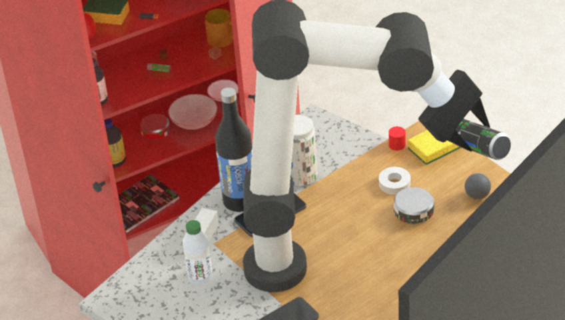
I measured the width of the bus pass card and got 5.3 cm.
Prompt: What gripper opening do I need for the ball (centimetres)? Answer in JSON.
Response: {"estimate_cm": 5}

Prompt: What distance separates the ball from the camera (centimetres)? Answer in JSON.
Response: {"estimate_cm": 302}

